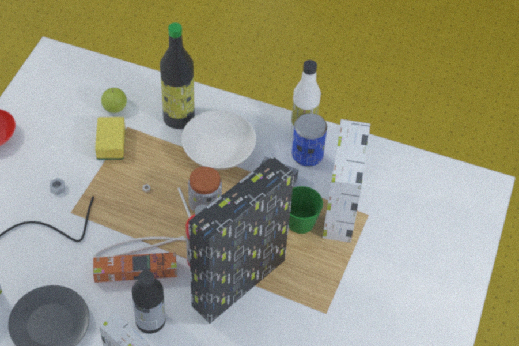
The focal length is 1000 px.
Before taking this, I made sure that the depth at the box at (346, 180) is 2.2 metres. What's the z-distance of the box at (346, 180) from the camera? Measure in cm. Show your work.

Distance from the camera = 220.0 cm (given)
So the depth is 220.0 cm.
